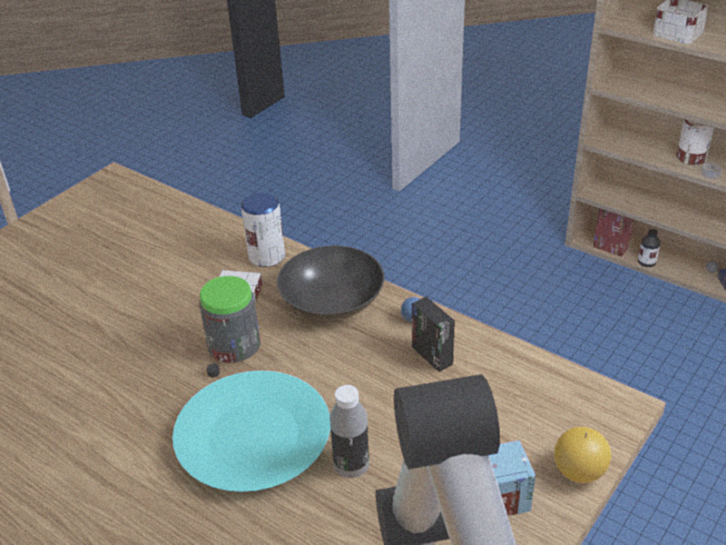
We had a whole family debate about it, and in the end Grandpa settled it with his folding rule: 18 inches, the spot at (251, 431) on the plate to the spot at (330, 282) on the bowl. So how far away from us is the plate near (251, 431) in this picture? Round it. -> ~68 inches
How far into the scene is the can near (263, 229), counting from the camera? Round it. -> ~81 inches
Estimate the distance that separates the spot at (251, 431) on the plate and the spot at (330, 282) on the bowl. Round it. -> 18 inches
